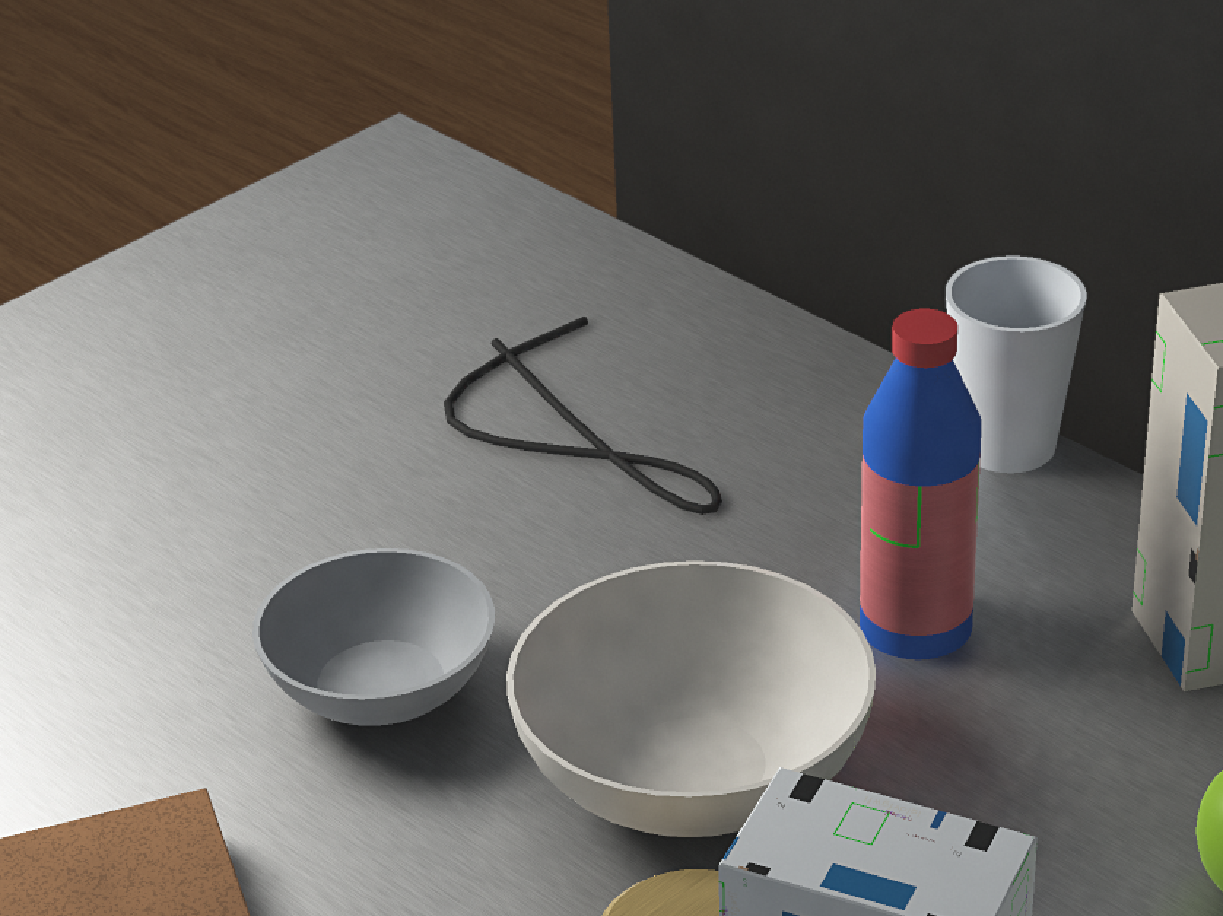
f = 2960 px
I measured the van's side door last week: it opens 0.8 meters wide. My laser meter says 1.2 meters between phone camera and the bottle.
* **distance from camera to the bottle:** 1.2 meters
